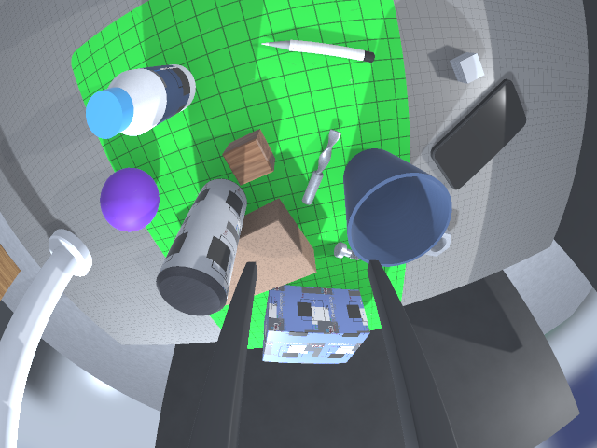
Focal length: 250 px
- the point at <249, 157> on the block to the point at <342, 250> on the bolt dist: 16 cm.
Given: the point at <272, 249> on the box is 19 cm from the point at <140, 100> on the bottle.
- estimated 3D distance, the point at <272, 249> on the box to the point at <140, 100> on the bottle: 19 cm.
